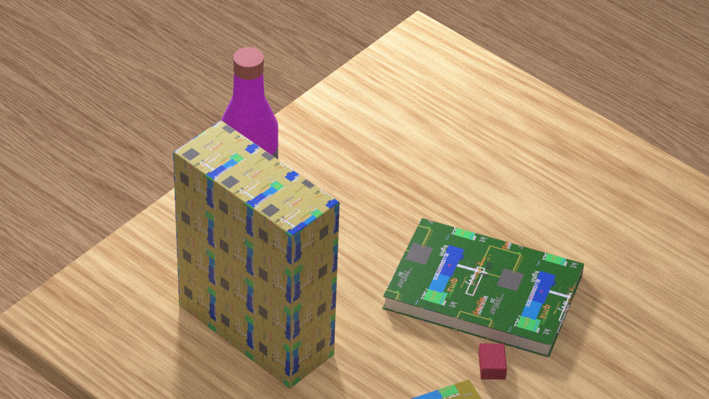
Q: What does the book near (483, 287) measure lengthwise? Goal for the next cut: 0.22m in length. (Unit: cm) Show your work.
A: Depth ≈ 218.8 cm
Edges: (400, 261), (567, 310)
Span in pixels = sqrt((567 - 400)^2 + (310 - 261)^2) = 174 px
Focal length ≈ 2140 px
Physical span = depth * span in pixels / focal length = 218.8 * 174 / 2140 = 17.8 cm
